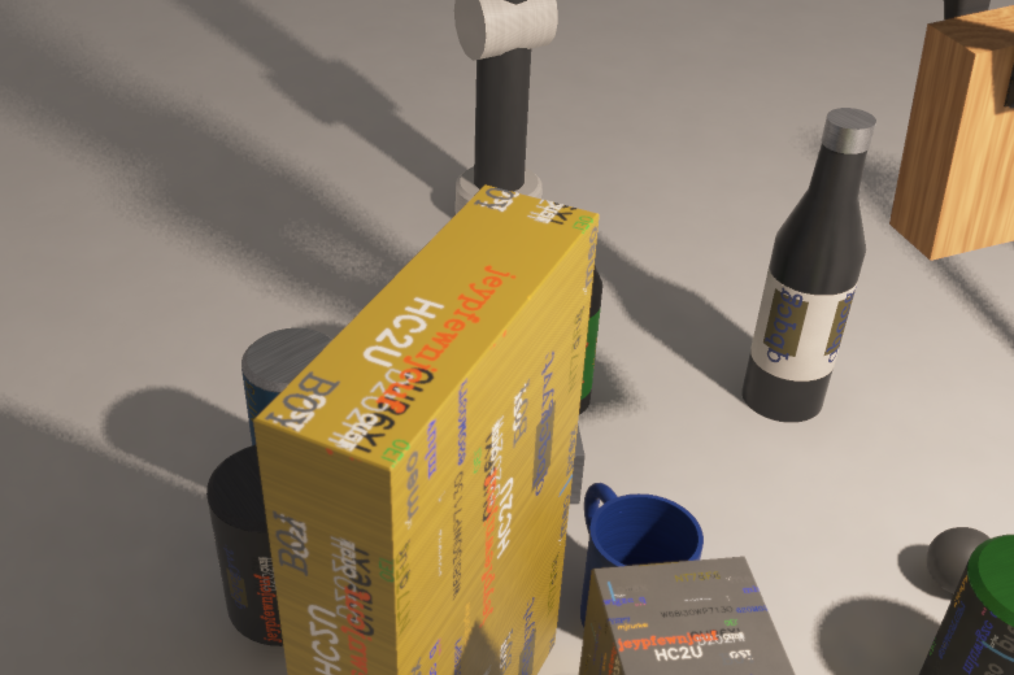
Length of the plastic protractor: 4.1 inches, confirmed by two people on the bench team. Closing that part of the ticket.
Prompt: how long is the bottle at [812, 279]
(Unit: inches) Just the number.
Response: 9.2

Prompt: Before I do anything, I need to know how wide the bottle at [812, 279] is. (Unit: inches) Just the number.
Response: 2.3

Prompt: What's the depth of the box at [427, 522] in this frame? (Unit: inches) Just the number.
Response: 17.7

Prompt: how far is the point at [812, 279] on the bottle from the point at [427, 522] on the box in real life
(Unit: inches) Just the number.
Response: 17.9

